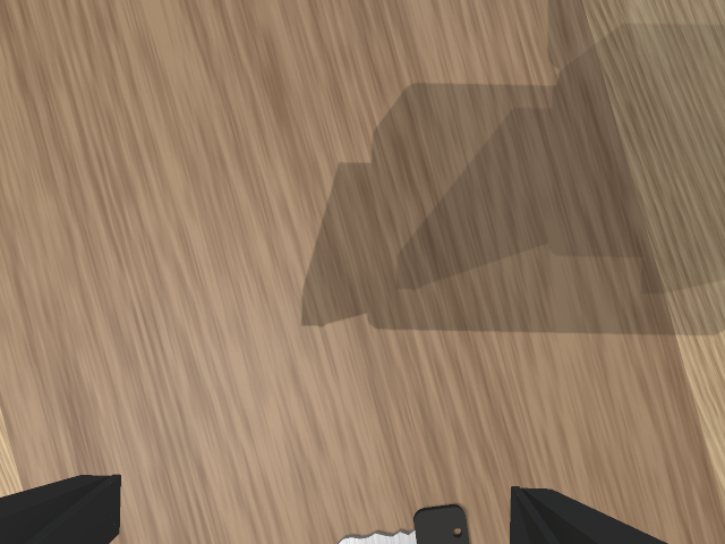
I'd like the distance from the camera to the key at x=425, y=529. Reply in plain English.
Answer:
Depth: 245 mm.
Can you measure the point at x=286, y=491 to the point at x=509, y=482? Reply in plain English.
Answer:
~97 mm
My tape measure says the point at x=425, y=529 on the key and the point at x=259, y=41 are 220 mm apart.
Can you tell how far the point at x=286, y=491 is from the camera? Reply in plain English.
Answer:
It's 246 mm away.
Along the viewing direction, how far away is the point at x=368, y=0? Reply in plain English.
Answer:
248 mm from the camera.
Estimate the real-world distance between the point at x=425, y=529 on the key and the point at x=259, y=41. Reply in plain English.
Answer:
I get 220 mm.
